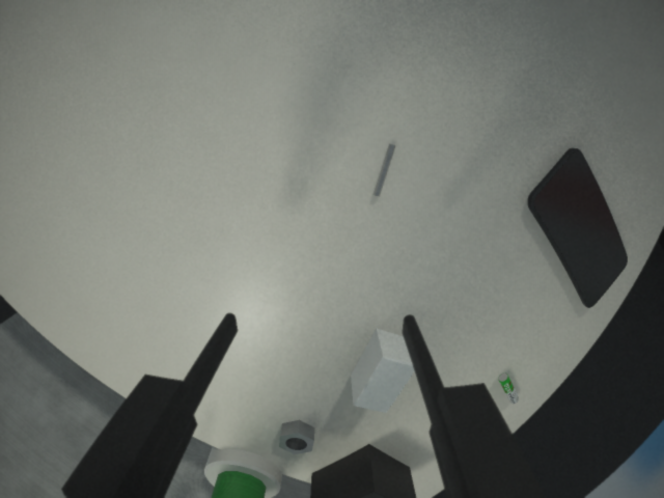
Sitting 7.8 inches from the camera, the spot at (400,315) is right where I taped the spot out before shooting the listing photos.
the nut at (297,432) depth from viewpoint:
8.4 inches
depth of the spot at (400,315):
7.8 inches
